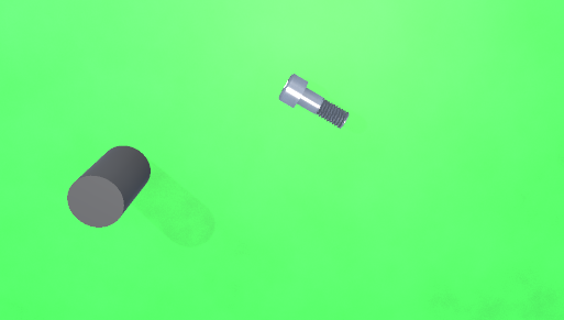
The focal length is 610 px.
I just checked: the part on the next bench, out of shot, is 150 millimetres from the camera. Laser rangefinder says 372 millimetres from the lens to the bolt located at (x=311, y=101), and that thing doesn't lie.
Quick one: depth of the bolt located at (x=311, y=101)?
372 millimetres

